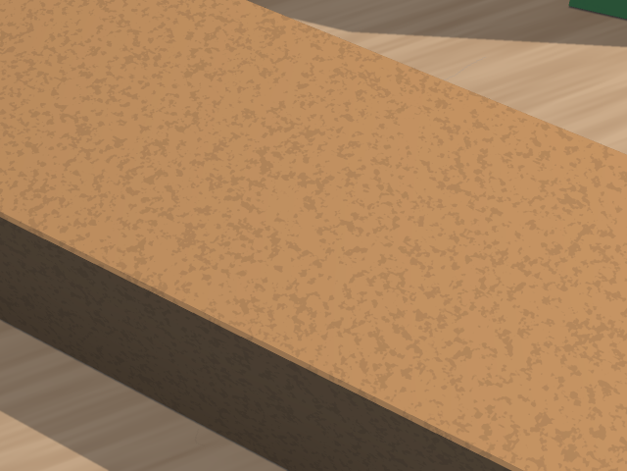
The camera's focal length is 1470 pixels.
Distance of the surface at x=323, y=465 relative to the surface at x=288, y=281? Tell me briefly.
The 3D distance between the surface at x=288, y=281 and the surface at x=323, y=465 comes to 1.8 inches.
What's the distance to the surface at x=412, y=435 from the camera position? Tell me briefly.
The camera sees the surface at x=412, y=435 at a depth of 11.9 inches.
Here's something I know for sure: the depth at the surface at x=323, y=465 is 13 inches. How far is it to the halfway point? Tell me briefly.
Going by the figure you gave, it's 6.5 inches.
